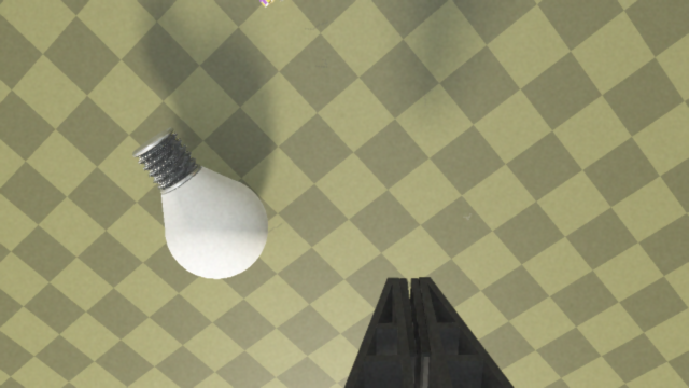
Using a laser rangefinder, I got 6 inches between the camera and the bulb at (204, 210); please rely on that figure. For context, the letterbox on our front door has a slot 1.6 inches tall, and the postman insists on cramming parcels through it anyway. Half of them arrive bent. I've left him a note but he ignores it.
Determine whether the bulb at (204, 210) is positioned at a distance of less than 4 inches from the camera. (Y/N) N
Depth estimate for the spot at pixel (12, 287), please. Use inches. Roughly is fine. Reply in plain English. The distance from the camera to the spot at pixel (12, 287) is 8 inches.
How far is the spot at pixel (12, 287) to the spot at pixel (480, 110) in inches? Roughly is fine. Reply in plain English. The 3D distance between the spot at pixel (12, 287) and the spot at pixel (480, 110) comes to 7 inches.
